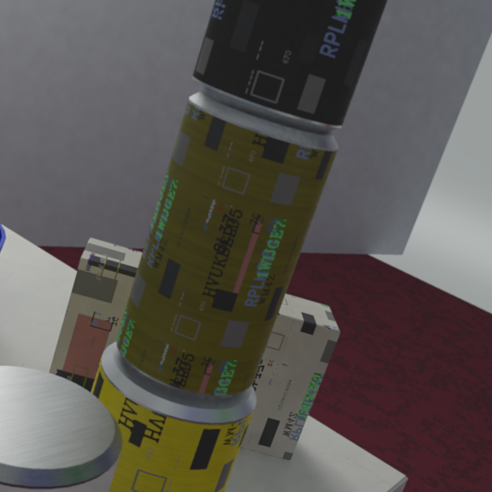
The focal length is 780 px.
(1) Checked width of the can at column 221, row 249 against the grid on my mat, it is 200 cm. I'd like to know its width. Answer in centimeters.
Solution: 200 cm can't be right. It looks like about 6.3 cm.
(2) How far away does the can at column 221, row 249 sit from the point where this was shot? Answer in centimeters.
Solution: 30.9 cm
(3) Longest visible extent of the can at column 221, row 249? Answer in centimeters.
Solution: 12 cm
